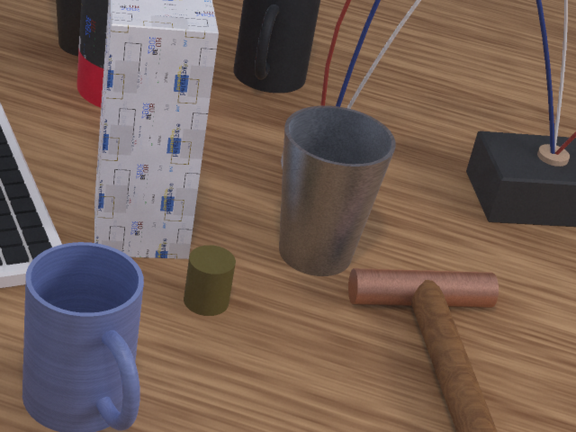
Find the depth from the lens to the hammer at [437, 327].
31.8 inches
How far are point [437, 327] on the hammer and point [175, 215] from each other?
8.2 inches
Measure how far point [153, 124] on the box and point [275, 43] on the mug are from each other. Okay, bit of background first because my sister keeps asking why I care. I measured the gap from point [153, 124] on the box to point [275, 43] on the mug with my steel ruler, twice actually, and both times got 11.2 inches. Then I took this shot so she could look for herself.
11.2 inches
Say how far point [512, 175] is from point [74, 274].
15 inches
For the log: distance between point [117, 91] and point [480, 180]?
13.5 inches
